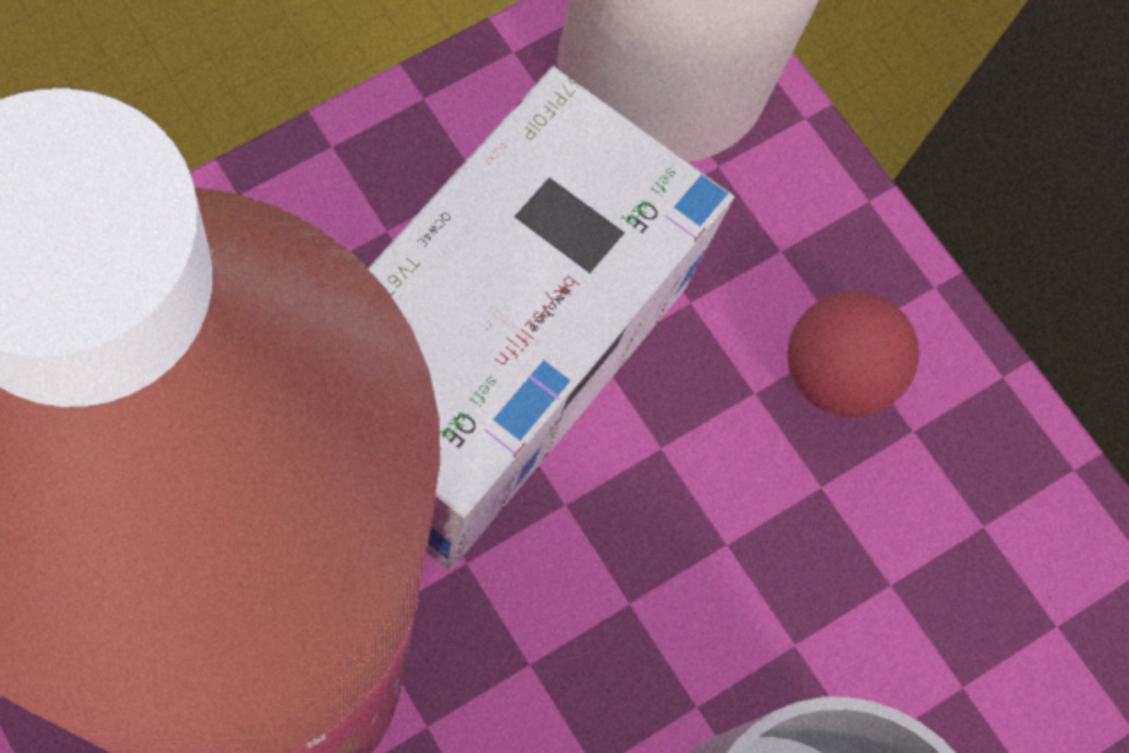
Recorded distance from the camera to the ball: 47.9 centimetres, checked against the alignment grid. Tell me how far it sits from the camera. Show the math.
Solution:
Distance = 47.9 cm (as stated)
There's nothing to calculate: the depth is 47.9 cm.
